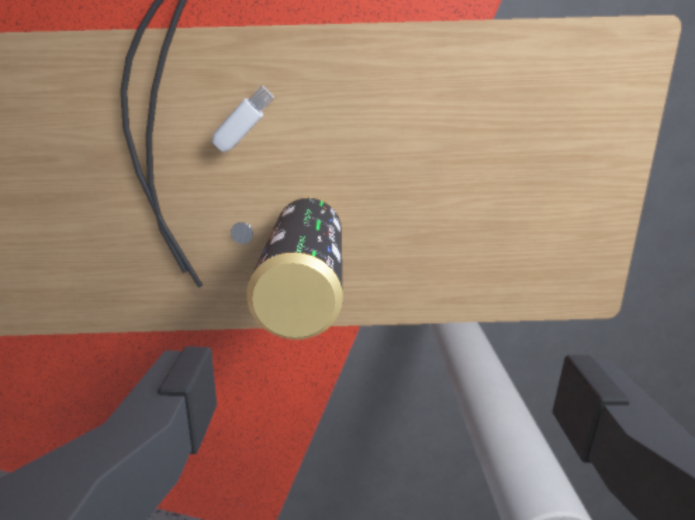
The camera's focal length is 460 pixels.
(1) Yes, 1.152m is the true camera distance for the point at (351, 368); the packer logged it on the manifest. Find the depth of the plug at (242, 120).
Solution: 0.29m
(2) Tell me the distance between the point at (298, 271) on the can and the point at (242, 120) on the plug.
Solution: 0.129m
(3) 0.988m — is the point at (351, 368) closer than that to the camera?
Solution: no
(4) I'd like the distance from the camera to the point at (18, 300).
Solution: 0.347m
